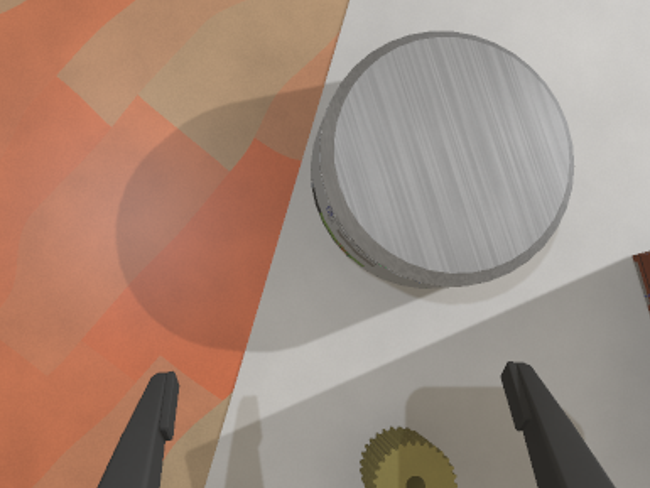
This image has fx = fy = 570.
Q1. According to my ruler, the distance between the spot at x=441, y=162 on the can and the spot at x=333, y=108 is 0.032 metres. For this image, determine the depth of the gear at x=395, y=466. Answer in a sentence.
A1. The distance from the camera to the gear at x=395, y=466 is 0.154 metres.

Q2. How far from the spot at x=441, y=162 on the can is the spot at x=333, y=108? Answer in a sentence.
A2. The spot at x=441, y=162 on the can and the spot at x=333, y=108 are 0.032 metres apart.

